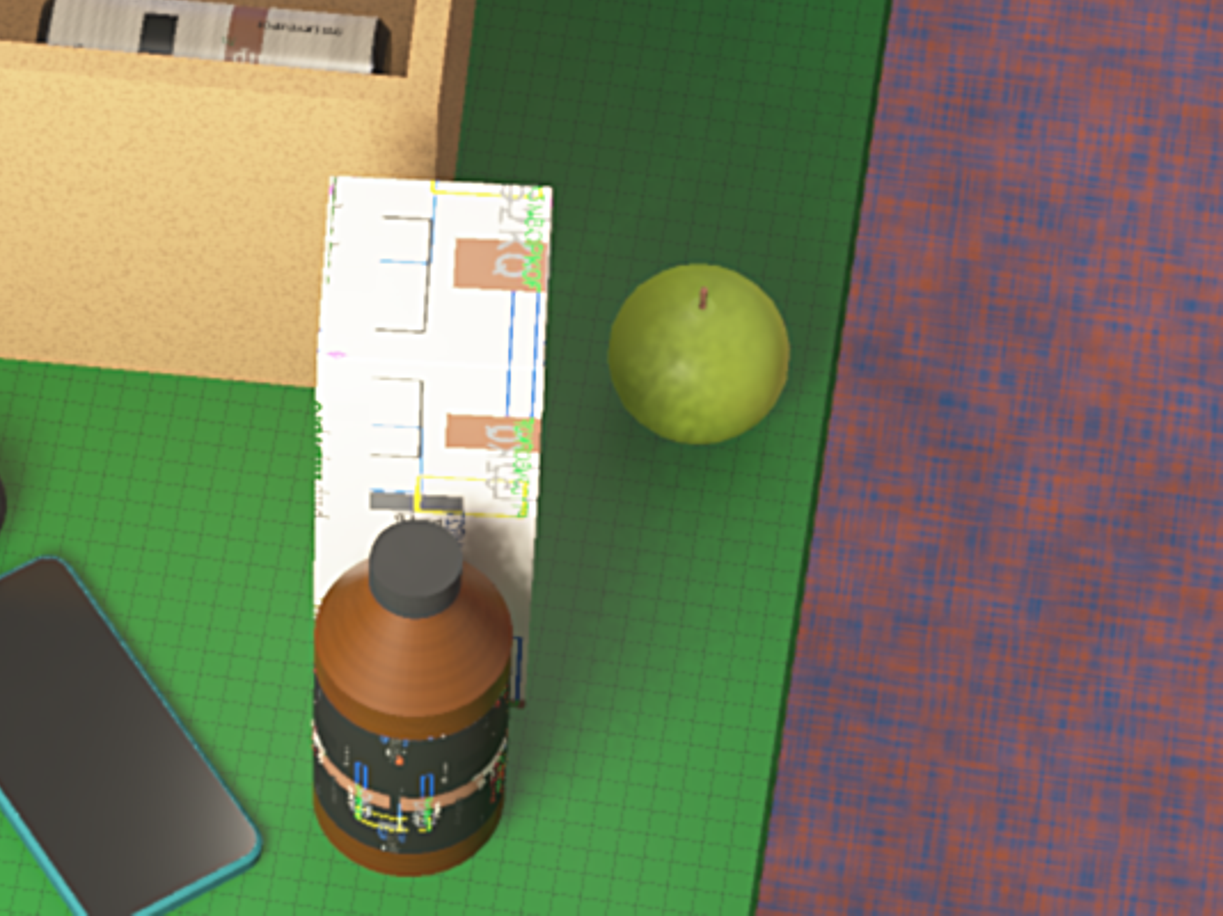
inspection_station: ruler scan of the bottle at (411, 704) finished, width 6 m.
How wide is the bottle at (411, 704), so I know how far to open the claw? About 6 cm, going by the photo. Is 6 m a typo?
